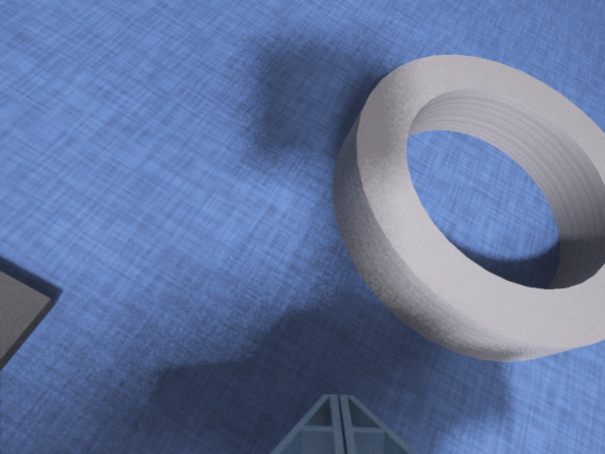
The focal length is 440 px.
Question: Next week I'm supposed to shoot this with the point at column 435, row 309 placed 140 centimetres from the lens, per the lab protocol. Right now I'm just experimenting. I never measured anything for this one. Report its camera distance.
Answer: around 12.3 centimetres

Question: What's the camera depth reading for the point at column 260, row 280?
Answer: around 13.3 centimetres

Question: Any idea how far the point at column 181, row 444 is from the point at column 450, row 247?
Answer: around 8.8 centimetres

